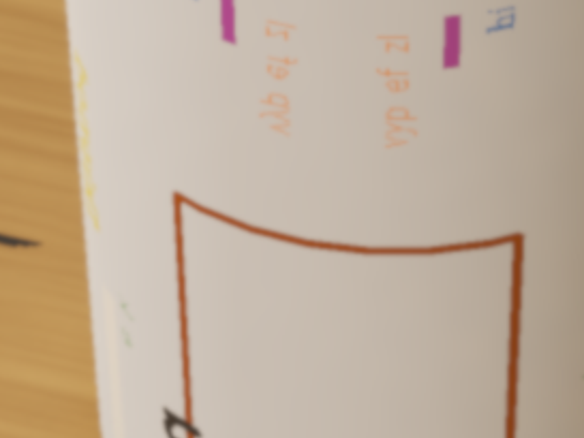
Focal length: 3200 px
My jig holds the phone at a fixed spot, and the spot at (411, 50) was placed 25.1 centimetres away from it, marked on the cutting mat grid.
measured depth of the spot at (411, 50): 25.1 centimetres.
